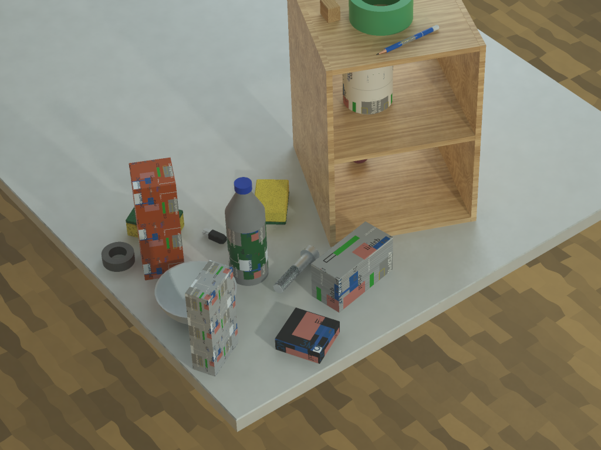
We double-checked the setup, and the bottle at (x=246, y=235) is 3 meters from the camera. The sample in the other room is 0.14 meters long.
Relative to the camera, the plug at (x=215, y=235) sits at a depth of 3.2 meters.
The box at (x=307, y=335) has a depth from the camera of 2.9 meters.
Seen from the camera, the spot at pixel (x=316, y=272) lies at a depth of 3 meters.
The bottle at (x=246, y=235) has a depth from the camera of 3 meters.
